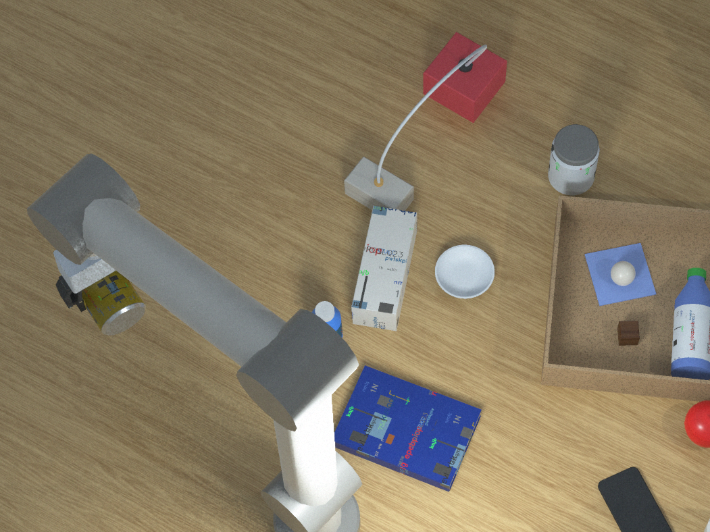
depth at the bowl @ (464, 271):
2.9 m
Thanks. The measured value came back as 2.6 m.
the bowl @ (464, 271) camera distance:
2.6 m
